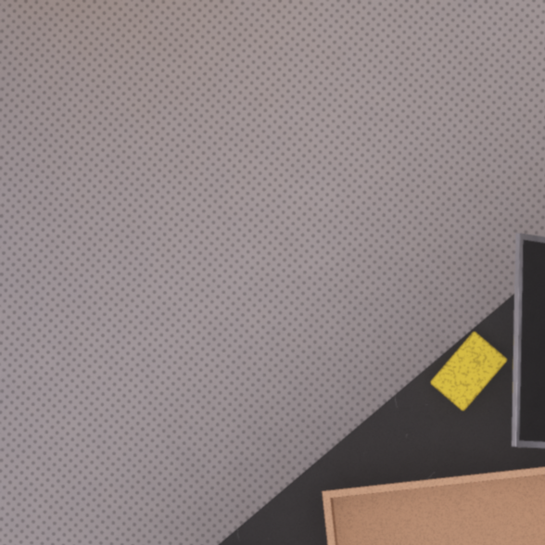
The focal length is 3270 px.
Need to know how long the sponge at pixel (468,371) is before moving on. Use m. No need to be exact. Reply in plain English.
The span of the sponge at pixel (468,371) along its longest direction is 0.1 m.
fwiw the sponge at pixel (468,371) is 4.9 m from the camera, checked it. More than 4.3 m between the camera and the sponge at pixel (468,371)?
Yes
